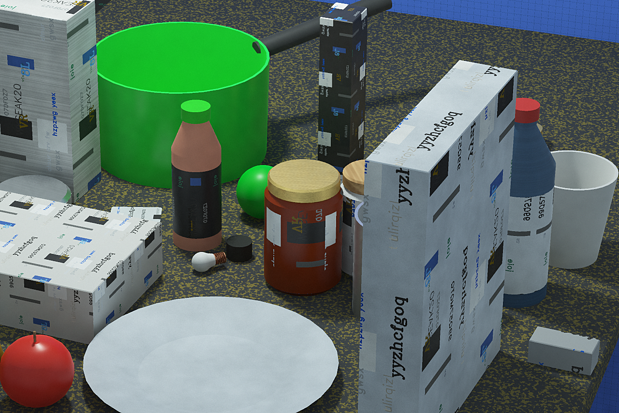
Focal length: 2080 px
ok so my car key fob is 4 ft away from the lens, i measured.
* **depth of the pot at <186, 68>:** 7.9 ft
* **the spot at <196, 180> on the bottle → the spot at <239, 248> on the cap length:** 0.3 ft
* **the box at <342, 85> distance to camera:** 7.3 ft
